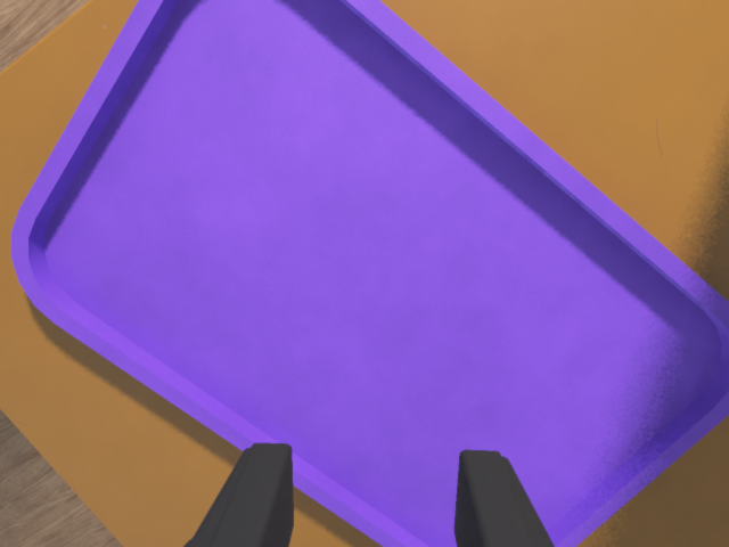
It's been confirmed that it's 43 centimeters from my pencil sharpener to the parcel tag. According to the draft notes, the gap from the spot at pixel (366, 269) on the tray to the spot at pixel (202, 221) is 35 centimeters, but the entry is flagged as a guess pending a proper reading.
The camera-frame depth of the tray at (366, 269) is 22 centimeters.
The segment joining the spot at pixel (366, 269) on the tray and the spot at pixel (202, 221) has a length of 7.6 centimeters.
